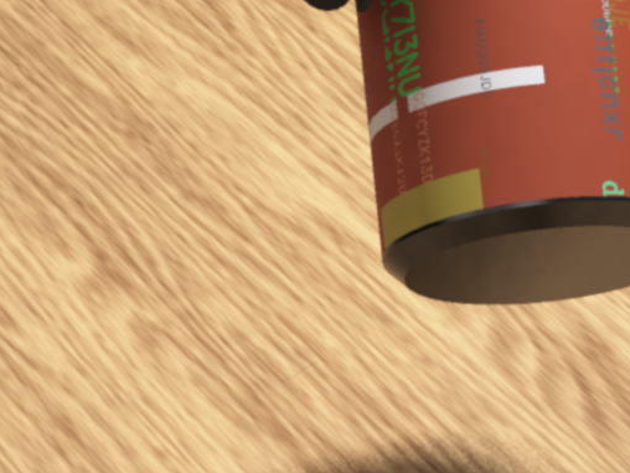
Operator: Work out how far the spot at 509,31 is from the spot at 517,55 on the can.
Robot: around 5 millimeters
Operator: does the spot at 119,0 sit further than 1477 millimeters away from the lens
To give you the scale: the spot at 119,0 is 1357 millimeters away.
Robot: no
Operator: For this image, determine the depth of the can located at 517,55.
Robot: around 1019 millimeters
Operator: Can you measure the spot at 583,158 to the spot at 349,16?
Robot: around 310 millimeters
